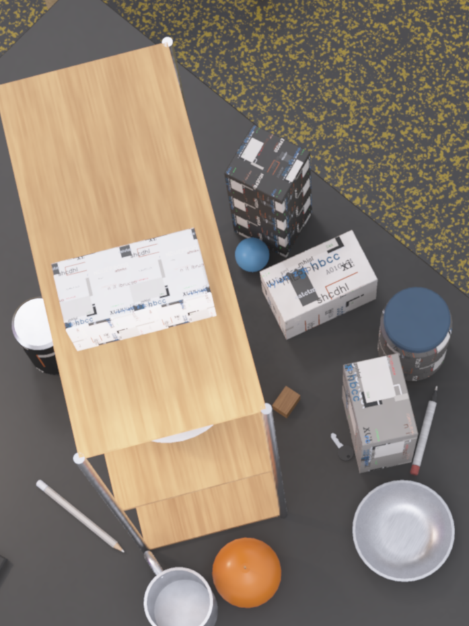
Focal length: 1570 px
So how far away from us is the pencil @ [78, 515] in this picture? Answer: 1.9 m
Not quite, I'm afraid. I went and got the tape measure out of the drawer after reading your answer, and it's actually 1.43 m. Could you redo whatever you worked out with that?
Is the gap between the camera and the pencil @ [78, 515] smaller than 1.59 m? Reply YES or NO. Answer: YES
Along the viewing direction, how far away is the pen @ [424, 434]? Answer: 1.43 m
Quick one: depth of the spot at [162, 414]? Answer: 1.04 m
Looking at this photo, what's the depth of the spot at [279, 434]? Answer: 1.45 m
